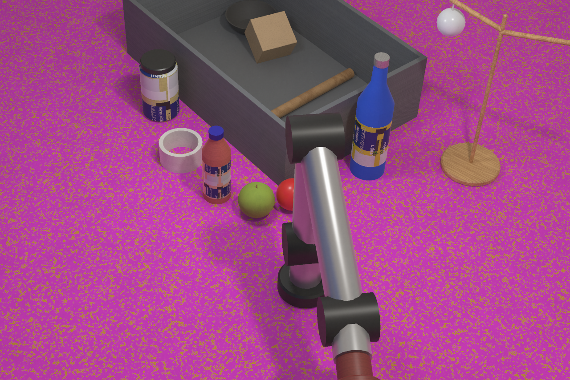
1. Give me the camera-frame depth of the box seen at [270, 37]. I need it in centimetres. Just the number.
231
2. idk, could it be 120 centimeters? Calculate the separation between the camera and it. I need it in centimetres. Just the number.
231
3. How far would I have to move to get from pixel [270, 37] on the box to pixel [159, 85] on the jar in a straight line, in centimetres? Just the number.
33
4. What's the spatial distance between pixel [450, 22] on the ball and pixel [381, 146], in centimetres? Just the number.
29
